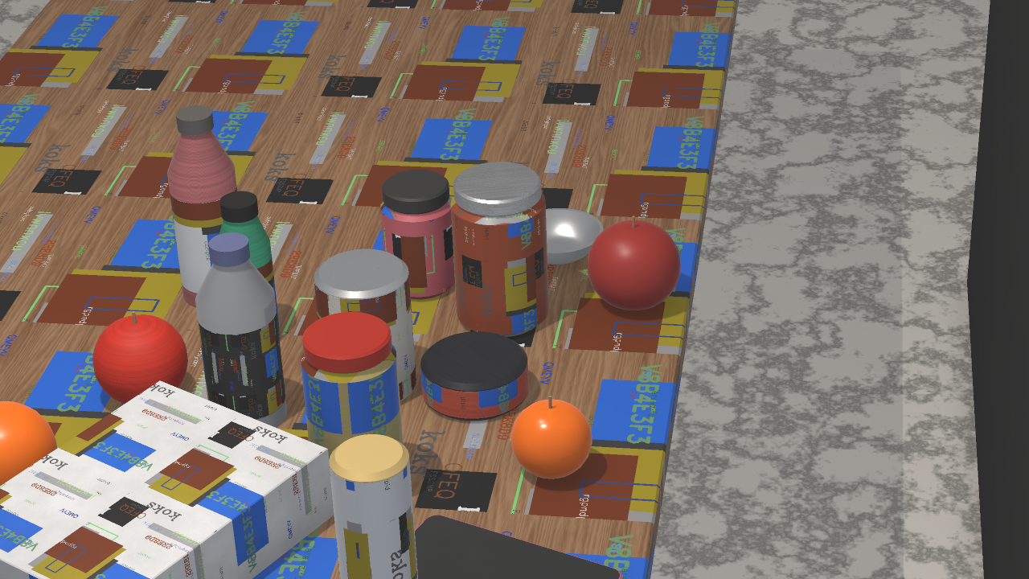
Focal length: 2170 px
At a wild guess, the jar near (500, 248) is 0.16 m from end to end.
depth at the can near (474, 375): 1.69 m
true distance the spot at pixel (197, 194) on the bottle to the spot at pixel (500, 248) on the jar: 0.26 m
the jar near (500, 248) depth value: 1.76 m
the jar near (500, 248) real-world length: 0.14 m
